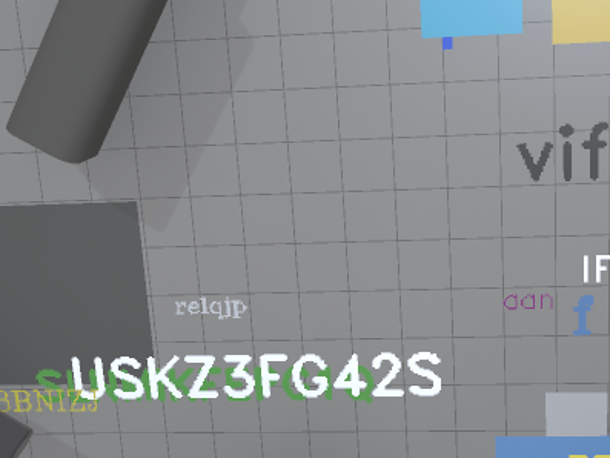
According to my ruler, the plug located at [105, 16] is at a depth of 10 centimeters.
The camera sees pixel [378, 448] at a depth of 11.9 centimeters.
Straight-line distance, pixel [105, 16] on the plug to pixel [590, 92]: 5.7 centimeters.
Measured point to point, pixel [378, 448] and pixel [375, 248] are 2.8 centimeters apart.
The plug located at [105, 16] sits 10 centimeters from the camera.
